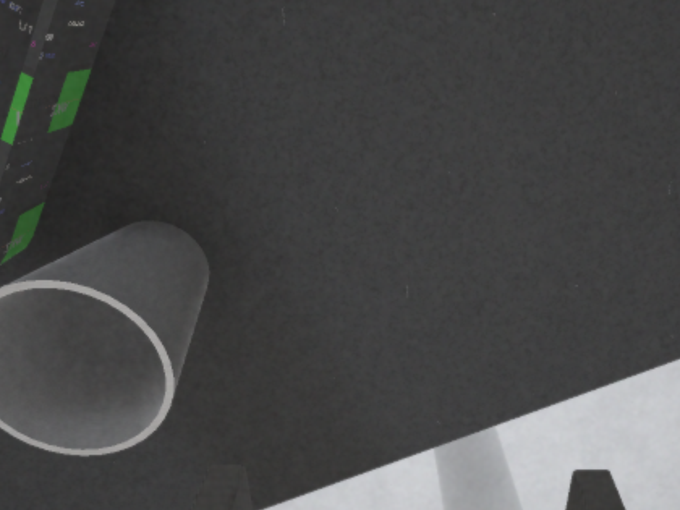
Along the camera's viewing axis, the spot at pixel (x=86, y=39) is 269 millimeters out.
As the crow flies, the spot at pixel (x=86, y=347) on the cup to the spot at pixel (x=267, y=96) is 150 millimeters.
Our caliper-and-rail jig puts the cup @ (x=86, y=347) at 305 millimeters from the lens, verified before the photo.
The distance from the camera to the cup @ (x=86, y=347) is 305 millimeters.
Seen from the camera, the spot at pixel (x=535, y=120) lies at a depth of 302 millimeters.
